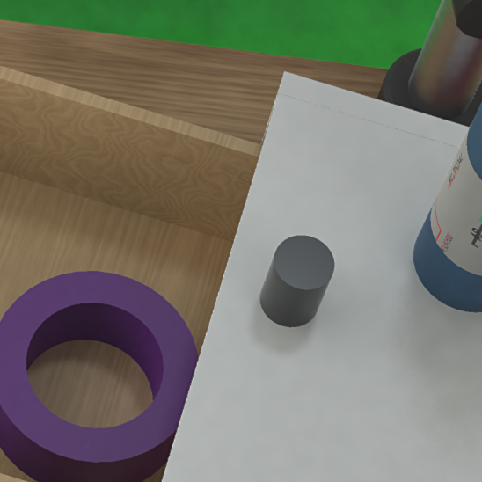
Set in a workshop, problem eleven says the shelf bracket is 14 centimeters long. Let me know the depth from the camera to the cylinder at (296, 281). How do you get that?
Physical size: about 2.9 cm
Opposite edges: (269, 269), (323, 292)
Apparent size = sqrt((323 - 269)^2 + (292 - 269)^2) = 59 px
Focal length: about 2250 px
Distance = focal length * physical size / apparent size = 2250 * 2.9 / 59 = 110.6 cm
